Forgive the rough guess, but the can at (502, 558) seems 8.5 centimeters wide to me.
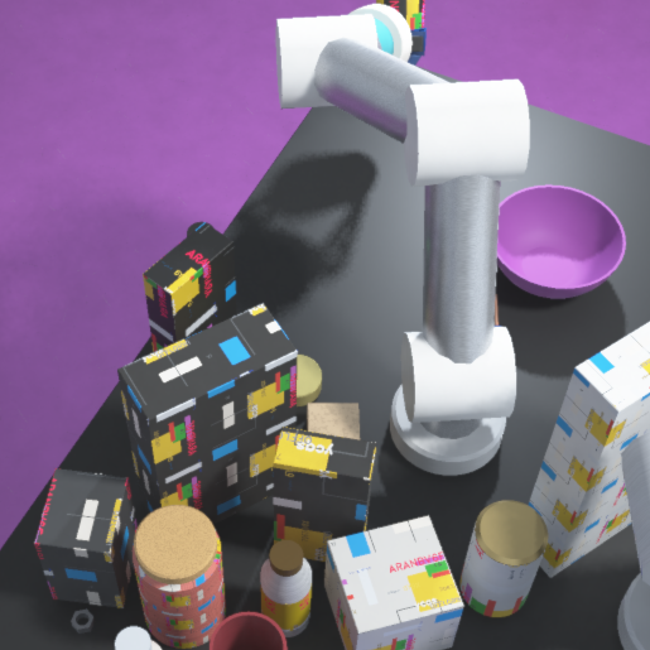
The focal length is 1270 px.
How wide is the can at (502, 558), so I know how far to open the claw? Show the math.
Distance from the camera ≈ 115.4 cm
Edge pixels: (470, 547), (537, 570)
Size in the image = sqrt((537 - 470)^2 + (570 - 547)^2) = 71 px
Physical size = distance from the camera * size in the image / focal length = 115.4 * 71 / 1270 = 6.5 cm
